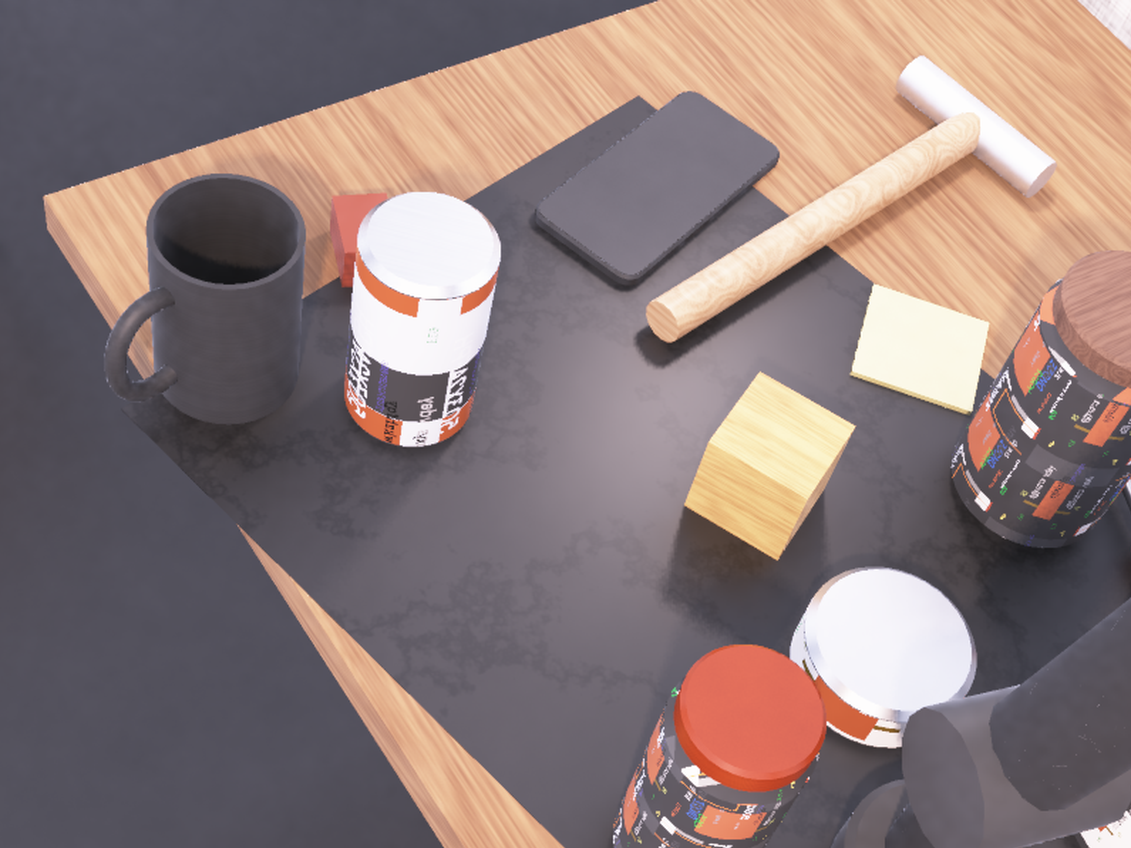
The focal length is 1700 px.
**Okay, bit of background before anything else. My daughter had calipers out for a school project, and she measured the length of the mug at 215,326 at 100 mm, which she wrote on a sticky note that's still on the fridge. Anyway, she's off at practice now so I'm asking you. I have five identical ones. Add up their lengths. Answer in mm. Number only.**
500

